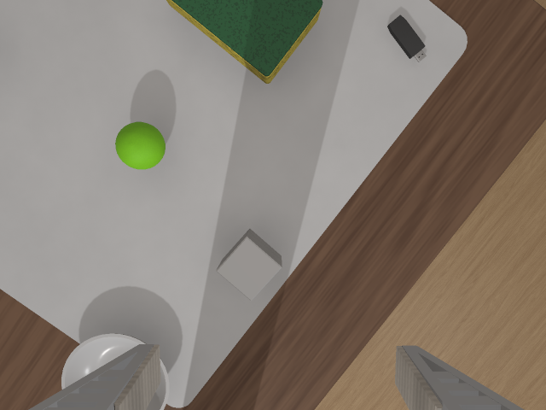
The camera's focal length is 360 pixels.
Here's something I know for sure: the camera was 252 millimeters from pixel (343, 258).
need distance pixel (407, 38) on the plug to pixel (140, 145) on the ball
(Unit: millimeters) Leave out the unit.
178
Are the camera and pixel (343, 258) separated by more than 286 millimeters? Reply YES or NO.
NO
